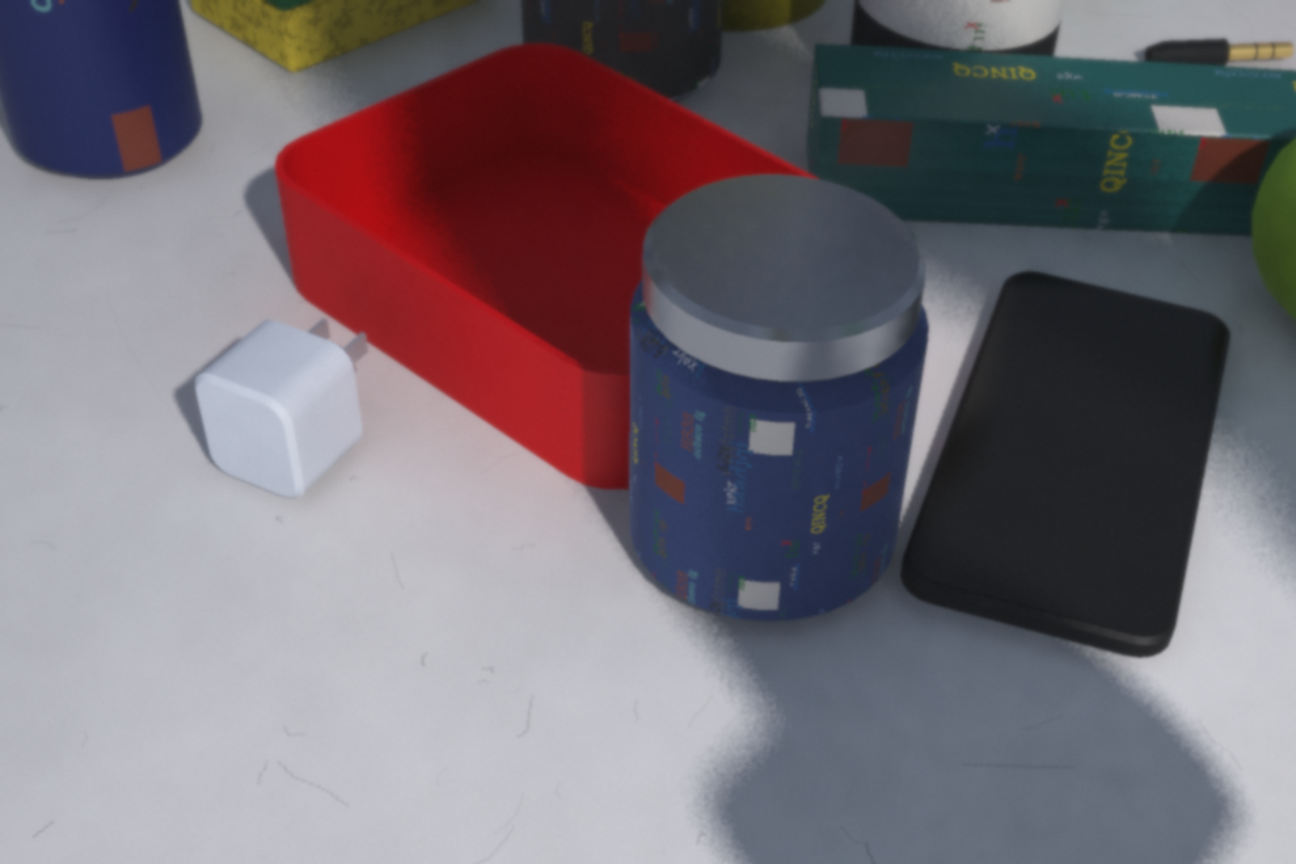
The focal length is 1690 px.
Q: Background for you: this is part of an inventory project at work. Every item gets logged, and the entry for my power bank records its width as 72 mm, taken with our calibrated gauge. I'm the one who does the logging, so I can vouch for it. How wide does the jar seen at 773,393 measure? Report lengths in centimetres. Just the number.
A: 7
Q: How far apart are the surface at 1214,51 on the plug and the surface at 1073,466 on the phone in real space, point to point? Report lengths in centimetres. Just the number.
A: 26.8
